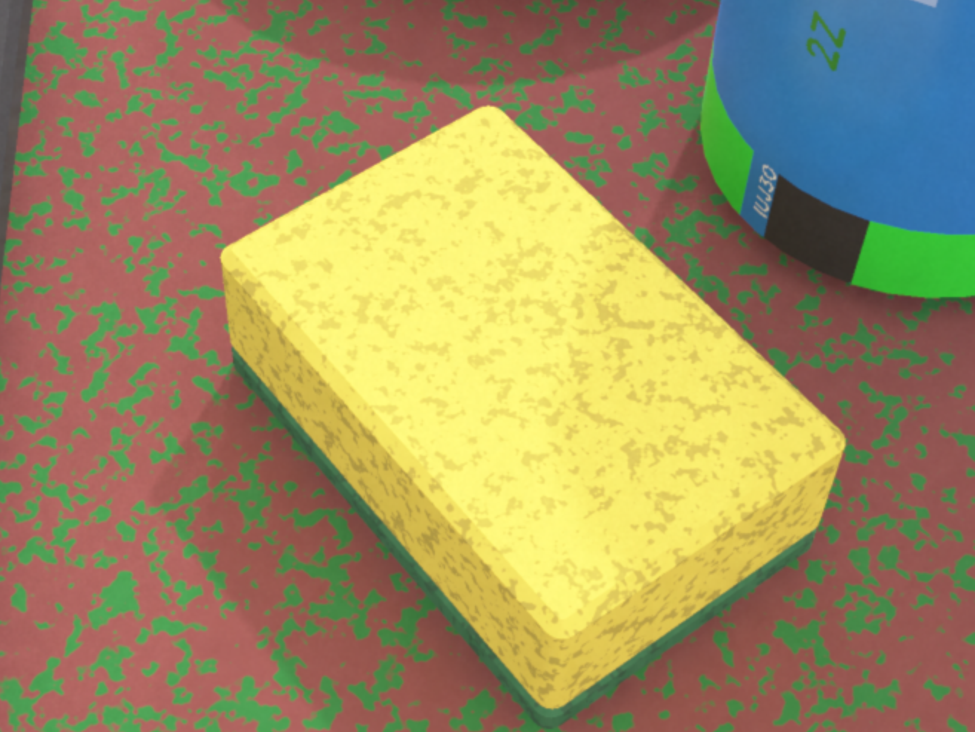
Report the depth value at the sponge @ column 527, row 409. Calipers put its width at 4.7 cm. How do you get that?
Actual size ≈ 4.7 cm, as given
Edge pixels: (368, 525), (668, 270)
Size in pixels = √((668 − 368)² + (525 − 270)²) = 394 px
Focal length ≈ 1900 px
Depth = focal length × actual size ÷ size in pixels = 1900 × 4.7 ÷ 394 = 22.7 cm
